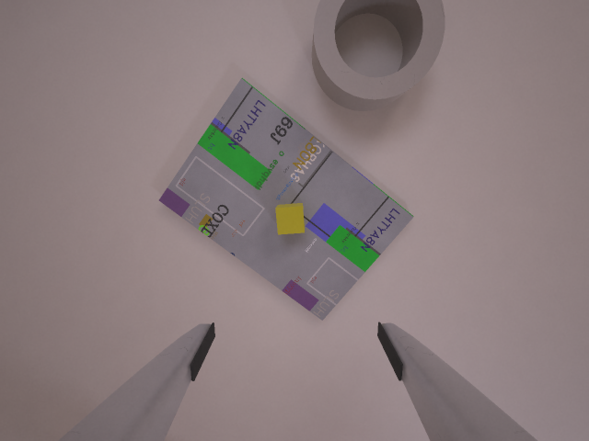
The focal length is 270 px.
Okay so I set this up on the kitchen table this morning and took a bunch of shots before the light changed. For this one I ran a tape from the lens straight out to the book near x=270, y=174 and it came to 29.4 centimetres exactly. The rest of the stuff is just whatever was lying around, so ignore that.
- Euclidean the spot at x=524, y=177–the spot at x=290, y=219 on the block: 26.4 centimetres
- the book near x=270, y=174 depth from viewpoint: 29.4 centimetres
